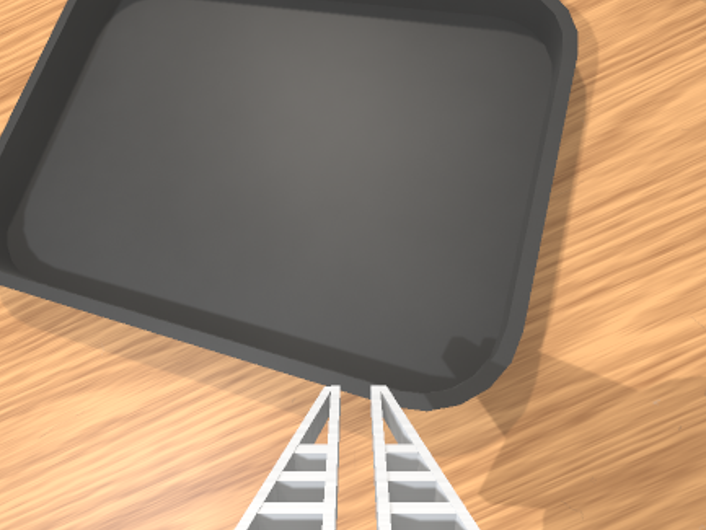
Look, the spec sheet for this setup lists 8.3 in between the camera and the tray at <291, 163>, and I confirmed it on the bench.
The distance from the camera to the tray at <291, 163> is 8.3 in.
